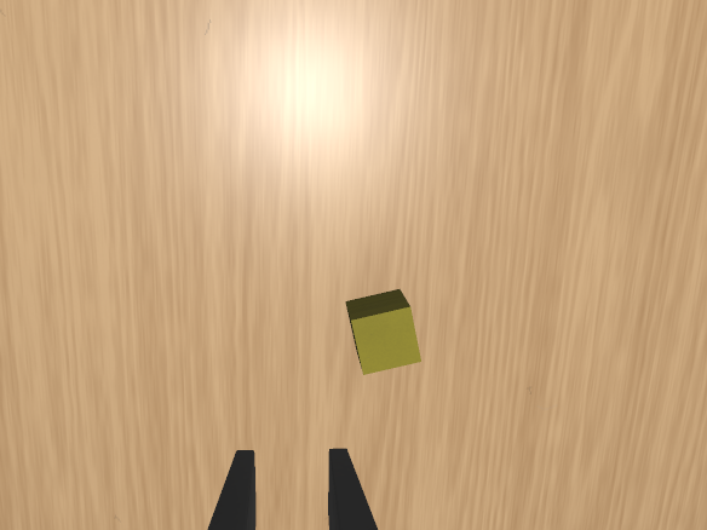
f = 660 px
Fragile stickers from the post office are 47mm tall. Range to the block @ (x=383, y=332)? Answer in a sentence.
The block @ (x=383, y=332) sits about 223mm away.

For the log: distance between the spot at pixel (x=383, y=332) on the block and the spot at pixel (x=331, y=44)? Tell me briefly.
98mm

